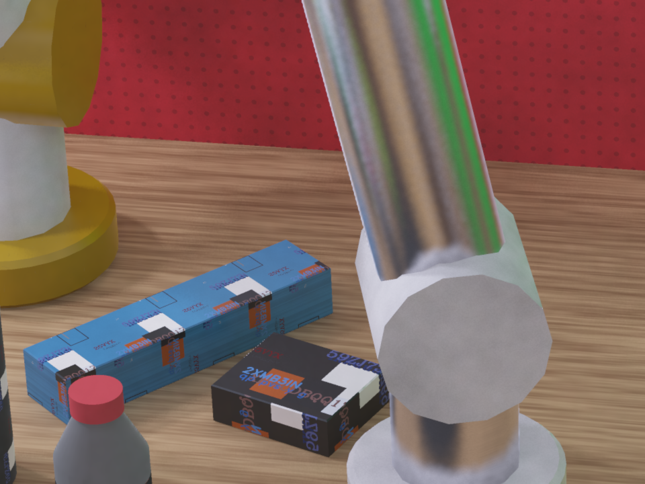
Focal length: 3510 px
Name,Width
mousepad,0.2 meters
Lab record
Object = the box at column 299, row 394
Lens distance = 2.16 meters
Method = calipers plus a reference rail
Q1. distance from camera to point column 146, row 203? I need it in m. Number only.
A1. 2.43

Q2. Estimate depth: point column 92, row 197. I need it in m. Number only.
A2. 2.36

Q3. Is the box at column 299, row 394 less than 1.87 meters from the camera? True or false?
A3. False.

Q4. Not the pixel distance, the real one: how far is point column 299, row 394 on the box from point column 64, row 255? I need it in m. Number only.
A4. 0.23

